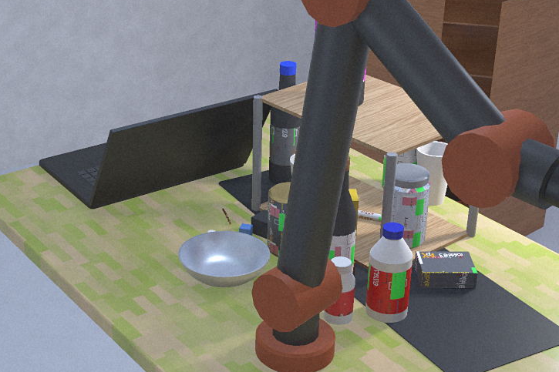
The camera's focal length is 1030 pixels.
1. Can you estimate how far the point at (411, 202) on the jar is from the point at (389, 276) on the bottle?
They're about 0.21 metres apart.
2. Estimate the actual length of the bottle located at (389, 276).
It's about 0.15 metres long.
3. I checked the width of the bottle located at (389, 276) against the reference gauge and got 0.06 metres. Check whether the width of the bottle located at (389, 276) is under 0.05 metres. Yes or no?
no
